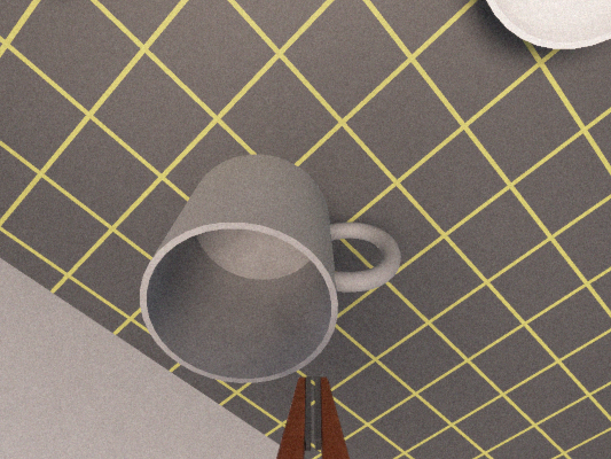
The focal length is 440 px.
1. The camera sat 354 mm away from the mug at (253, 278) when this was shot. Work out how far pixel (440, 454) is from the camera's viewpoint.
455 mm.
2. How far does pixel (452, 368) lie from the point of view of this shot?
402 mm.
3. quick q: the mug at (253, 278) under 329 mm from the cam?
No.
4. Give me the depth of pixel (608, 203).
328 mm.
